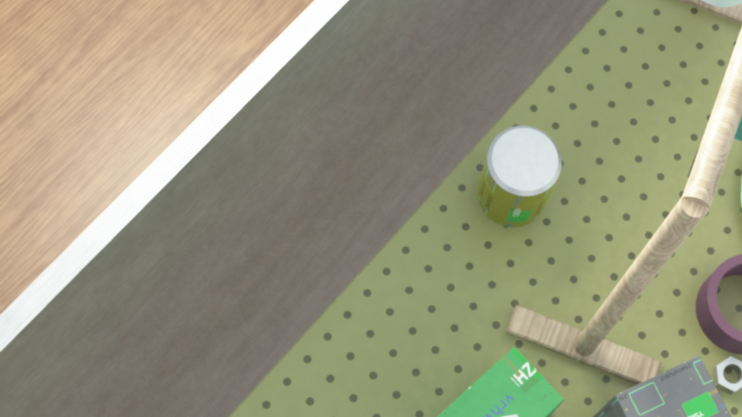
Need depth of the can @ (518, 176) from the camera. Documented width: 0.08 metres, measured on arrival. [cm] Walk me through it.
True size ≈ 8.0 cm (your figure)
Opposite edges: (485, 162), (551, 190)
Apparent size = √((551 − 485)² + (190 − 162)²) = 72 px
Focal length ≈ 1410 px
Depth = focal length × true size / apparent size = 1410 × 8.0 / 72 = 156.7 cm
